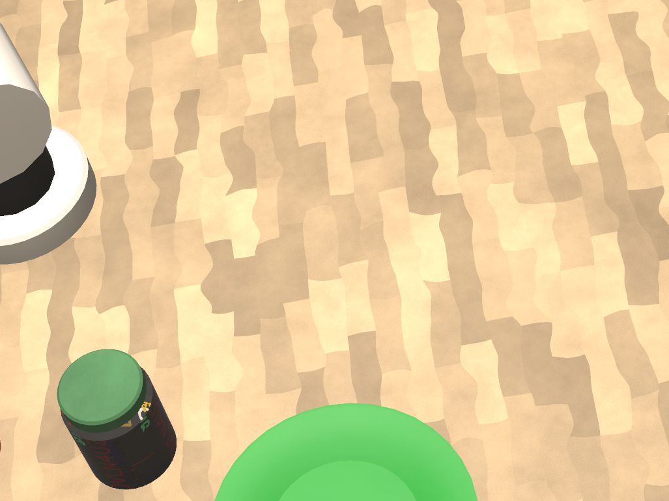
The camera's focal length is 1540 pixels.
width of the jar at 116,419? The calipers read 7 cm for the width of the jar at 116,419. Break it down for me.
Actual size = 7.0 cm (given)
No estimate is needed, so the answer is 7.0 cm.
